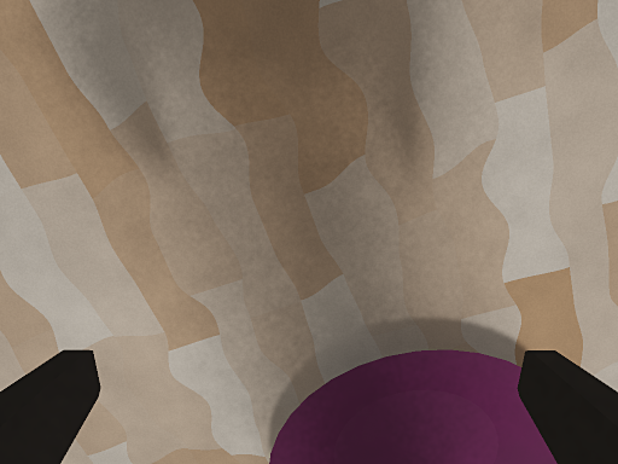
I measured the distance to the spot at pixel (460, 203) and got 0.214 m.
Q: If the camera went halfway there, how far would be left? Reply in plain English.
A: Going by the figure you gave, it's 0.107 m.
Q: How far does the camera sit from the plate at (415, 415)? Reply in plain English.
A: The scene depth at the plate at (415, 415) is 0.261 m.
